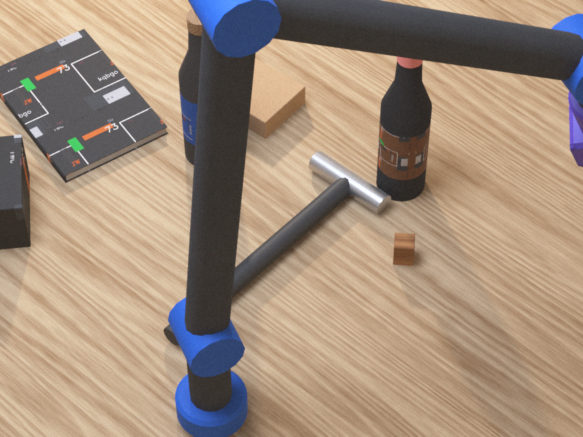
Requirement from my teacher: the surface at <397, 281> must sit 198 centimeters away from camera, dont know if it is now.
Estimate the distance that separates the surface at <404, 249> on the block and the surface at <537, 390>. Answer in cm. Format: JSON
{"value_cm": 23}
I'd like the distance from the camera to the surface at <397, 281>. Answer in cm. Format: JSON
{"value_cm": 183}
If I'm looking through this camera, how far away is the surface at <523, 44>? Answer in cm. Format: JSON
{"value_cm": 141}
